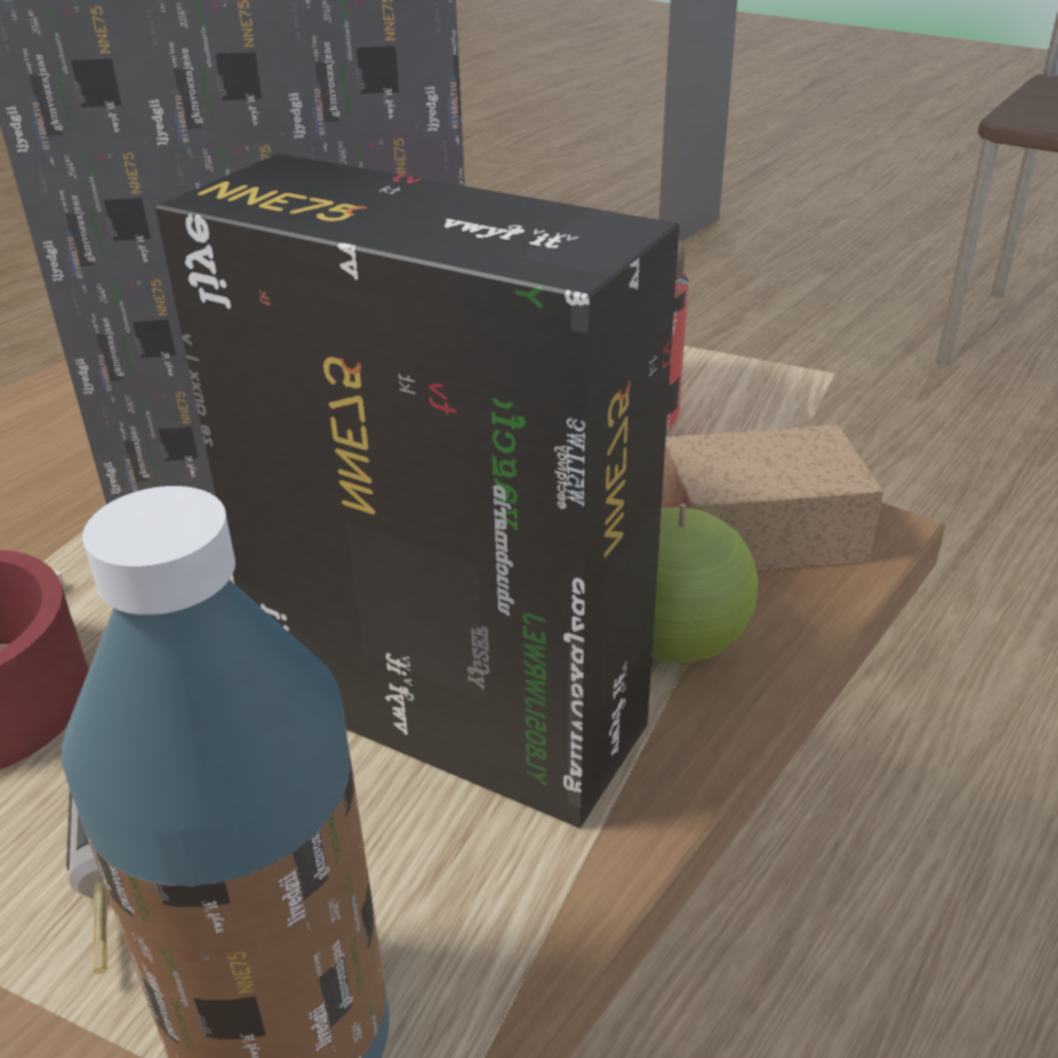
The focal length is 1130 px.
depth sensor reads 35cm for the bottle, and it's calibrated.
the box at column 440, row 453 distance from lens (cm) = 49.2
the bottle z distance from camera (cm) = 35
